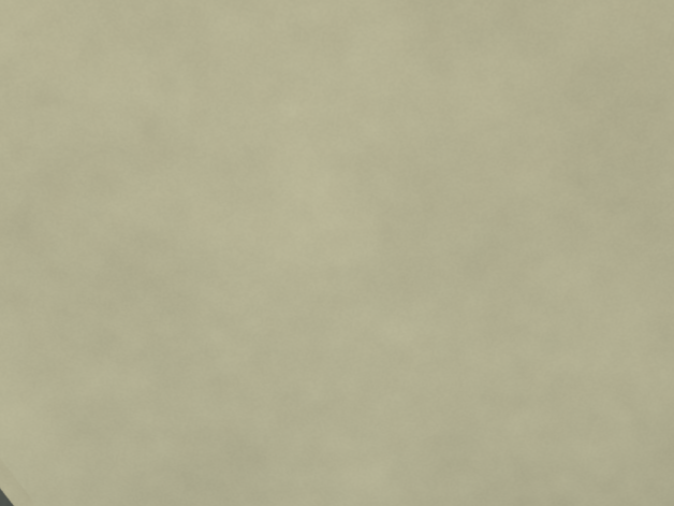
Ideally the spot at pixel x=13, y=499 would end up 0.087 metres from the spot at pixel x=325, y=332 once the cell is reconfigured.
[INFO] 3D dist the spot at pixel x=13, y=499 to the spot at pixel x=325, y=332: 0.109 metres
